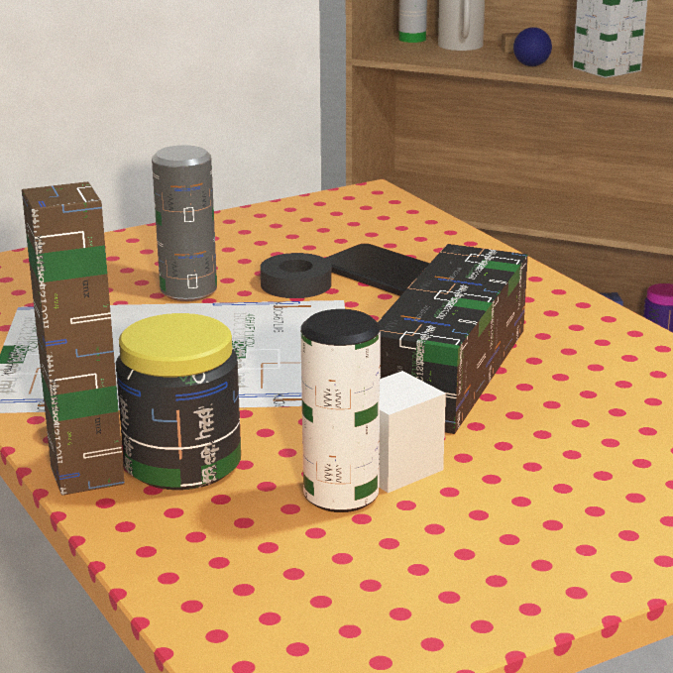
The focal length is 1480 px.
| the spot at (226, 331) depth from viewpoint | 1.043 metres. |
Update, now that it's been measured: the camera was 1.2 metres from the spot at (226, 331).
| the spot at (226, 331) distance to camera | 1.2 metres. |
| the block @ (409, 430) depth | 1.192 metres. |
